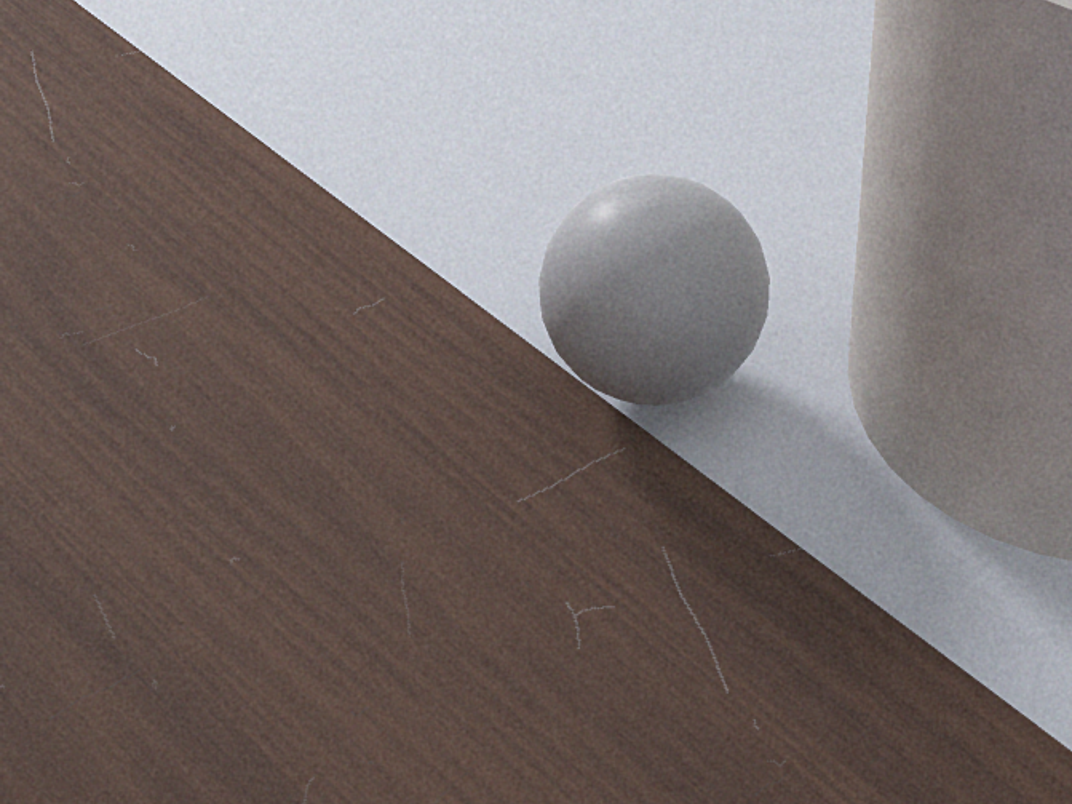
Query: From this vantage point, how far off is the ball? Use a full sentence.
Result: The ball sits 35.9 centimeters from the camera.
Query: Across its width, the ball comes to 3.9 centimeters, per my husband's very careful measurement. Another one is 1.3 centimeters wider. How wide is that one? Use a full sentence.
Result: That would be 5.2 centimeters.
